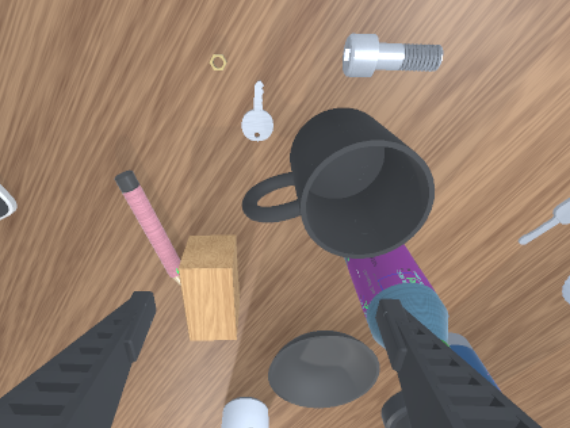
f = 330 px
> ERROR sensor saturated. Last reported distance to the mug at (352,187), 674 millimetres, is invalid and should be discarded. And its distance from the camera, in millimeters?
roughly 261 millimetres
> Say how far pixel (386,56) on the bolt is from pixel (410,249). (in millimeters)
roughly 168 millimetres
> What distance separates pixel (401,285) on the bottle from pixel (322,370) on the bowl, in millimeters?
roughly 193 millimetres
